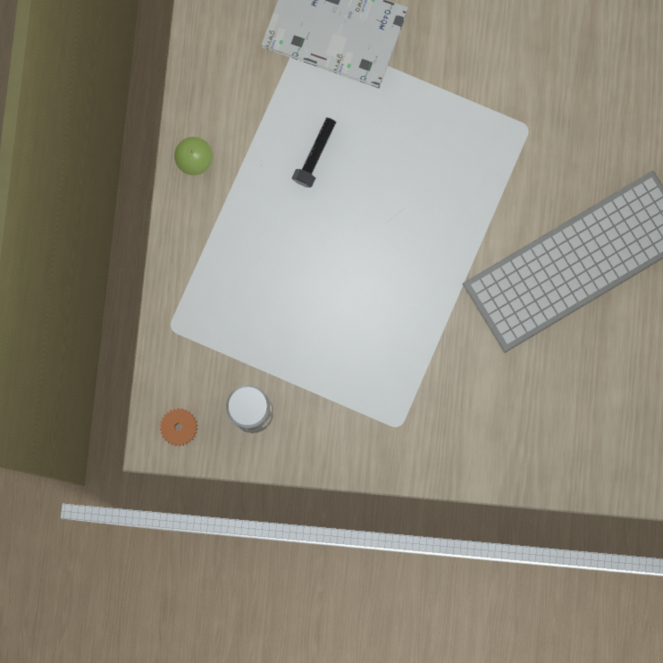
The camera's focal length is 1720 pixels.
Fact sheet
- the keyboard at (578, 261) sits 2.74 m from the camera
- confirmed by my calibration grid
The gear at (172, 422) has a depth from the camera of 2.72 m.
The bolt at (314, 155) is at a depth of 2.76 m.
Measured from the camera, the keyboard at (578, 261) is 2.74 m away.
